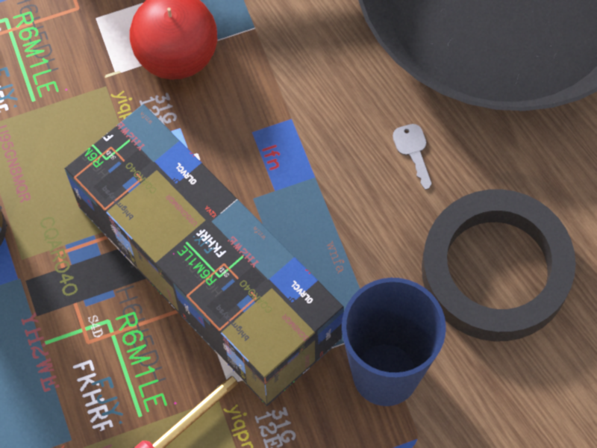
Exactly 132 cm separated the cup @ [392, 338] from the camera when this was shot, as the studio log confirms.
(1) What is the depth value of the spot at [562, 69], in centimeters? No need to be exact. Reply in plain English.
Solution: That's 143 cm.
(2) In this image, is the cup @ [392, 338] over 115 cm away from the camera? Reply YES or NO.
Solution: YES
